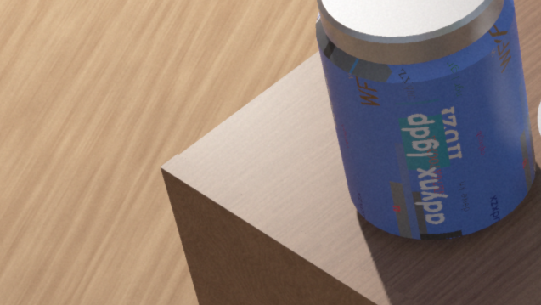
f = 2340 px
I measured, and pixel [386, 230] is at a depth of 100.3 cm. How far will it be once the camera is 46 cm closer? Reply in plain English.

Going by the figure you gave, it's 54.3 cm.

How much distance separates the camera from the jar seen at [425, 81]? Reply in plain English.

It's 93.5 cm away.

